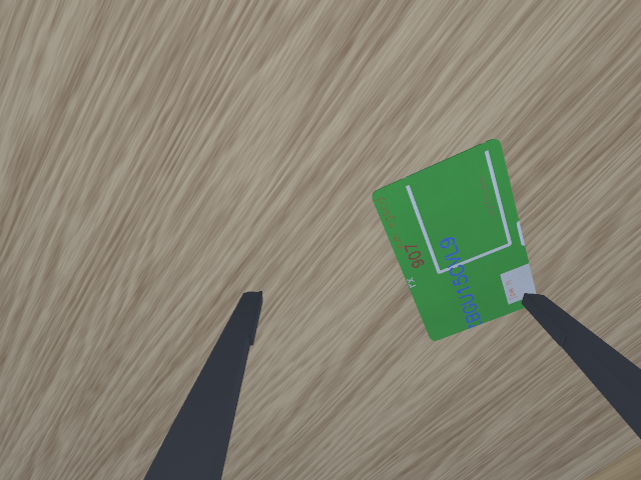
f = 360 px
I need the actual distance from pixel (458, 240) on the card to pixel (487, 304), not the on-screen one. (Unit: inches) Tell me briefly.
Around 1.6 in.
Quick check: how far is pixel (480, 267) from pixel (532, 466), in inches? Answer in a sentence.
It's about 6.2 in.
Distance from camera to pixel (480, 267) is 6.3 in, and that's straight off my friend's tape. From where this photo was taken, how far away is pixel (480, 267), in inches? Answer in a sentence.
The camera is 6.3 in from pixel (480, 267).
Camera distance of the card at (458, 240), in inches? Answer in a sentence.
The depth is 6.1 in.
